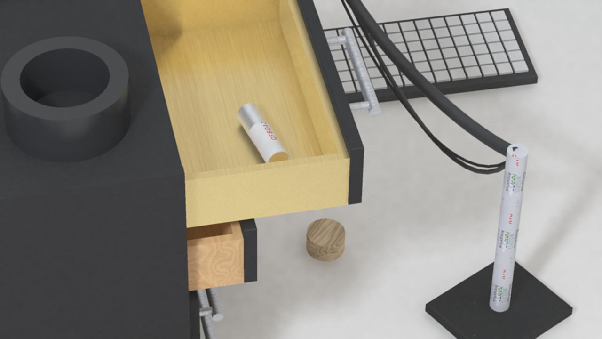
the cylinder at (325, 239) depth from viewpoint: 7.3 feet
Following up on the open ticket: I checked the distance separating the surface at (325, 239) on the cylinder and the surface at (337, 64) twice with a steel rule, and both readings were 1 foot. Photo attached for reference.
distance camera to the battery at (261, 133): 6.2 feet
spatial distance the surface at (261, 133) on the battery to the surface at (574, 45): 2.5 feet
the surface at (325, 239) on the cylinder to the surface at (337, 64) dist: 1 foot
